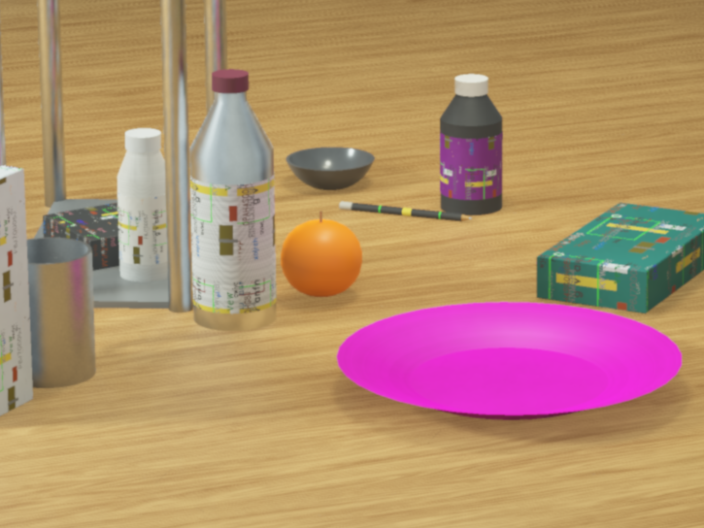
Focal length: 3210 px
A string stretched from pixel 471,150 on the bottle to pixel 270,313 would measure 0.36 m.
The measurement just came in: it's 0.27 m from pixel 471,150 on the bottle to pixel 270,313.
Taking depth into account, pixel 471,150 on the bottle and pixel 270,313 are 0.27 m apart.
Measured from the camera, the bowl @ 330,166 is 2.31 m away.
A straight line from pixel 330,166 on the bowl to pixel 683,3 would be 0.63 m long.
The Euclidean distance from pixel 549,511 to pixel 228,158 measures 0.37 m.
